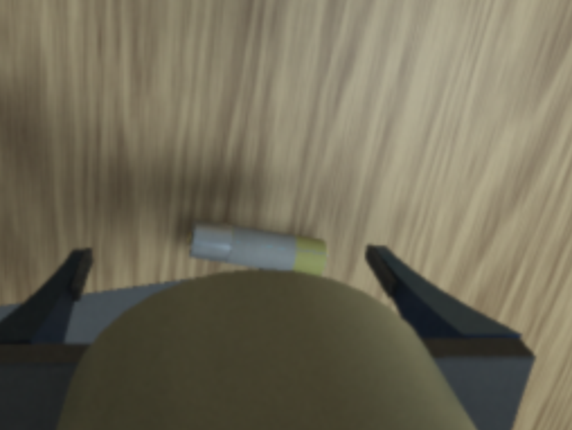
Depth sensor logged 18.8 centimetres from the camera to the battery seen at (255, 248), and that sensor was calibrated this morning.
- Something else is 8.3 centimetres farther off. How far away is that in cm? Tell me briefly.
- That comes to 27.1 centimetres.
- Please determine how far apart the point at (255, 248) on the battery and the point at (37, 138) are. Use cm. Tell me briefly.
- It comes to 9.1 centimetres.
